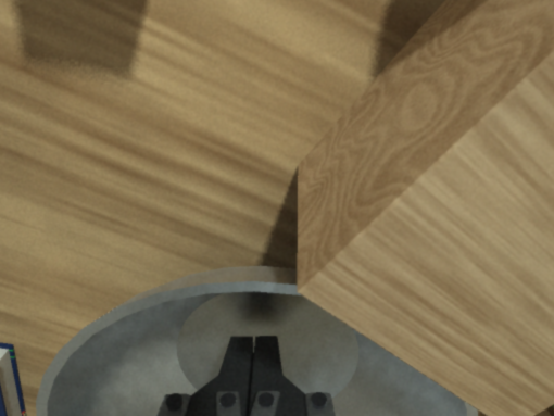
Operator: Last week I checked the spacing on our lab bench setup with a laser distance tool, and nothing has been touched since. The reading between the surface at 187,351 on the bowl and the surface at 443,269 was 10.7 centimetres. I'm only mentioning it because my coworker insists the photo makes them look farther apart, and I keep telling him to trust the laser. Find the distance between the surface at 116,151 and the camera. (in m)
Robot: 0.11 m from the camera.
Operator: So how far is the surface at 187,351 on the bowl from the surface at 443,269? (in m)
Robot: Straight line: 0.107 m.
